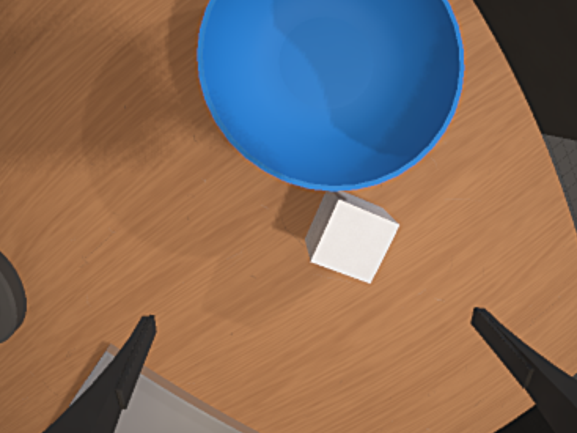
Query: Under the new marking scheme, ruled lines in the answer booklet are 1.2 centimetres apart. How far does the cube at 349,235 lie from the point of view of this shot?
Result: 23.8 centimetres.
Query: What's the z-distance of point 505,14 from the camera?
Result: 68 centimetres.
